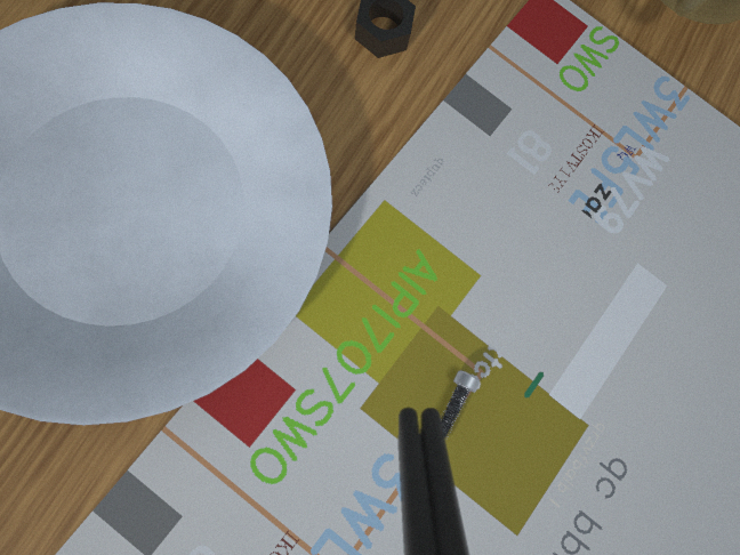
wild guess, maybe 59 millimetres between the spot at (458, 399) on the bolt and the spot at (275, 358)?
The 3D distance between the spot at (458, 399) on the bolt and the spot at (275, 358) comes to 97 millimetres.
